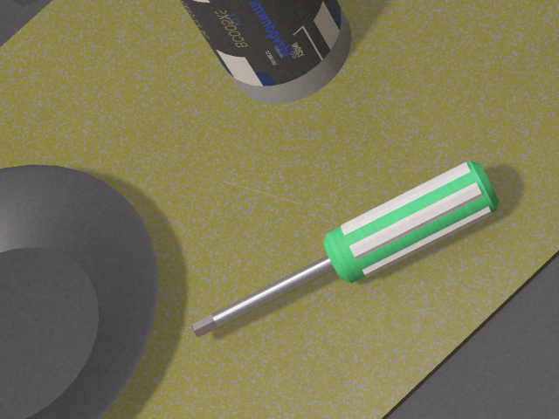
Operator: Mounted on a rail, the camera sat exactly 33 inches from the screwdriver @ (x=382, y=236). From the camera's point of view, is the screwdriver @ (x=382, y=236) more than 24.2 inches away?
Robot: Yes.
